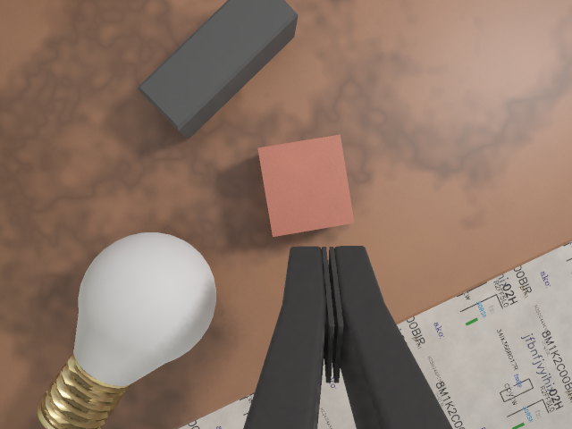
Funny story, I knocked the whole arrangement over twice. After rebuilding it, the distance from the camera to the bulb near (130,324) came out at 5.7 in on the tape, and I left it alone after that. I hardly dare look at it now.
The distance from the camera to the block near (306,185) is 6.8 in.
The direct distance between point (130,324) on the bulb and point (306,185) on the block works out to 3.2 in.
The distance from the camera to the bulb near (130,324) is 5.7 in.
